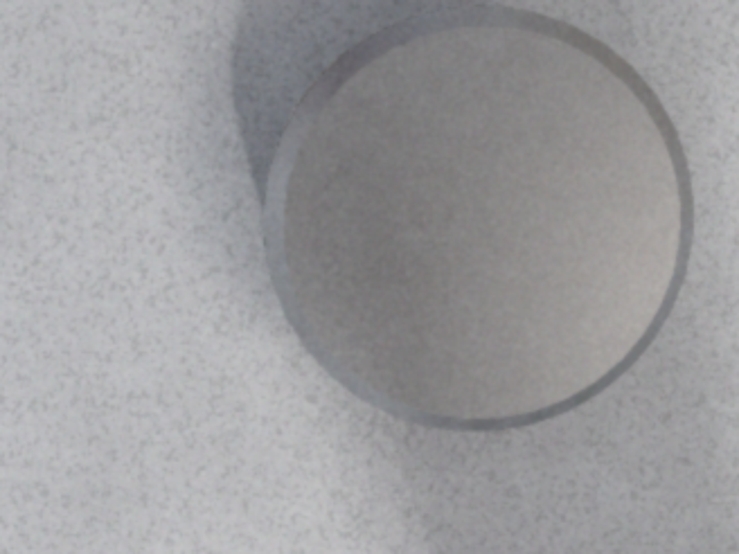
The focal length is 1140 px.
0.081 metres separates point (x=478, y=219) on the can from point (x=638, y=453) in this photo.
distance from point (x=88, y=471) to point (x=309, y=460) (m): 0.051
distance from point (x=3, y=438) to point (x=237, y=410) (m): 0.054
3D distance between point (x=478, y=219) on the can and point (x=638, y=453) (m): 0.081
